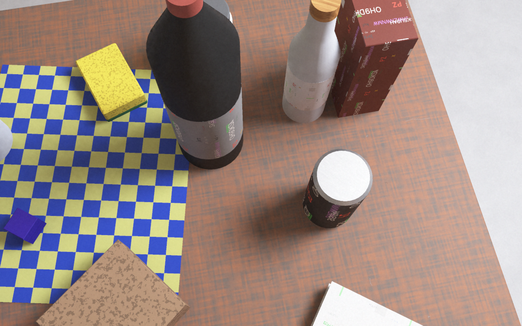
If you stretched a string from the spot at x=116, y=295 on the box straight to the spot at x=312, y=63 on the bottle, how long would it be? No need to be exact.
Estimated: 34 cm.
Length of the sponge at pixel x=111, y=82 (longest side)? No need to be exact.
Roughly 10 cm at its longest.
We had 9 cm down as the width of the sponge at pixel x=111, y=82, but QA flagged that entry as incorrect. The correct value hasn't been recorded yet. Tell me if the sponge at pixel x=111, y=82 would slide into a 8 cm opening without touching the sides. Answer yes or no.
Yes.
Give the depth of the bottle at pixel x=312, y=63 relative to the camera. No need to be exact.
Estimated at 57 cm.
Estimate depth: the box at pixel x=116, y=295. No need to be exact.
Estimated at 57 cm.
